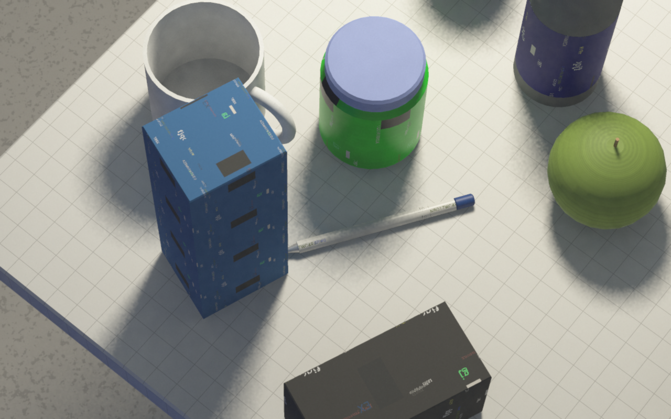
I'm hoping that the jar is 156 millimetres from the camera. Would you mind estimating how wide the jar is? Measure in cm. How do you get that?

Depth ~ 130.6 cm
Opposite edges: (320, 91), (426, 94)
Span in pixels = sqrt((426 - 320)**2 + (94 - 91)**2) = 106 px
Focal length ~ 1870 px
Actual span = depth * span in pixels / focal length = 130.6 * 106 / 1870 = 7.4 cm
